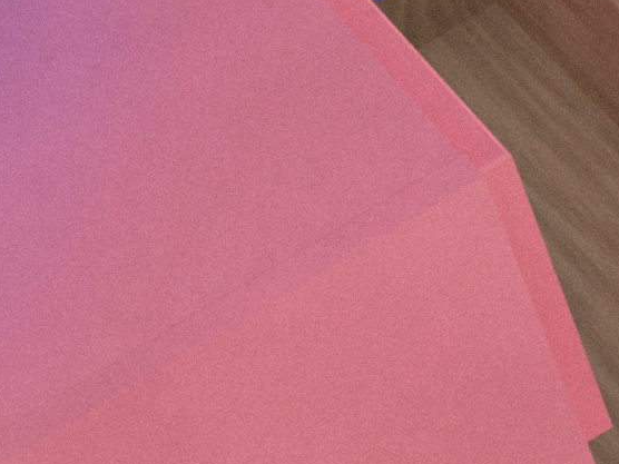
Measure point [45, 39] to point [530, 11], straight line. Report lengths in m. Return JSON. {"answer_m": 0.313}
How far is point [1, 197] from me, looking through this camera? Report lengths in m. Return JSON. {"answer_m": 0.604}
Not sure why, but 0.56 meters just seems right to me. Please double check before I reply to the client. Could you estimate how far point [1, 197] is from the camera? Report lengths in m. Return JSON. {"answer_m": 0.604}
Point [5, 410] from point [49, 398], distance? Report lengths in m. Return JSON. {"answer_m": 0.011}
